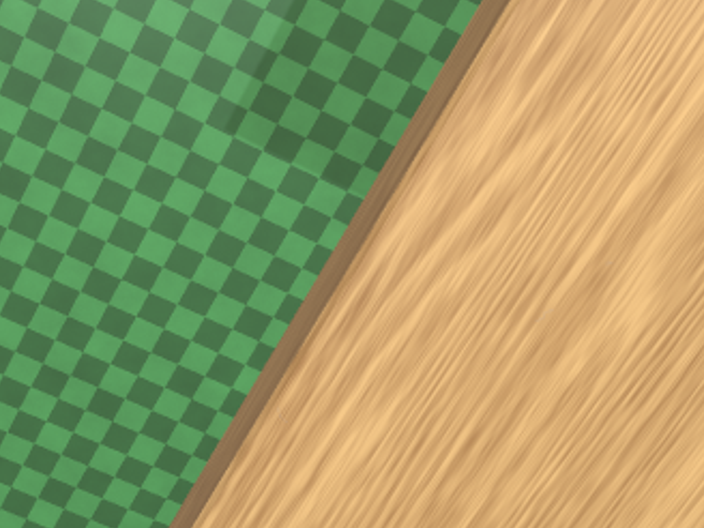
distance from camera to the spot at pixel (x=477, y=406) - 44 centimetres
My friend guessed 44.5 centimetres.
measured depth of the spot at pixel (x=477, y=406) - 44 centimetres
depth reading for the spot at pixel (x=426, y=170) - 40 centimetres
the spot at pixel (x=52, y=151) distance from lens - 112.7 centimetres
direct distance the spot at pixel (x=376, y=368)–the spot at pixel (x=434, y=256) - 4.5 centimetres
